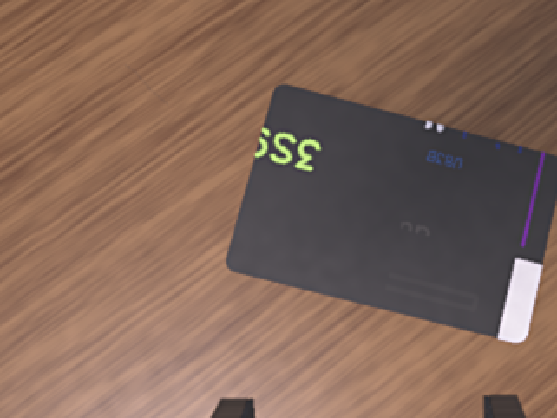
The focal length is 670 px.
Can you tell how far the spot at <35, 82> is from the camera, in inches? 7.7 inches
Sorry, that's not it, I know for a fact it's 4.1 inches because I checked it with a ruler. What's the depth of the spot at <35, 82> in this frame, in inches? 4.1 inches
